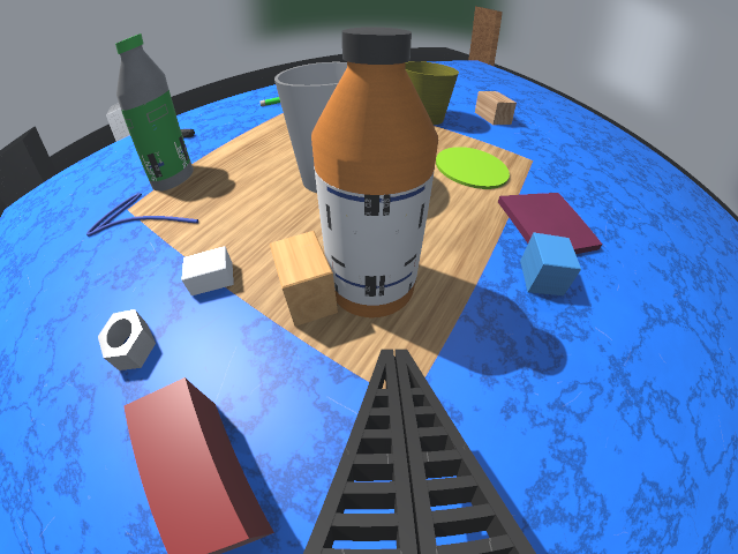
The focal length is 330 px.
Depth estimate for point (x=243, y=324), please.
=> 21.7 cm
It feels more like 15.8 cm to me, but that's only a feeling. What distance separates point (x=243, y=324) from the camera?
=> 21.7 cm
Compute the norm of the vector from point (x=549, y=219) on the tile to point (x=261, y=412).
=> 29.7 cm
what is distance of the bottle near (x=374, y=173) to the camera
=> 13.6 cm
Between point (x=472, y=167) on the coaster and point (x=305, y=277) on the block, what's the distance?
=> 25.3 cm
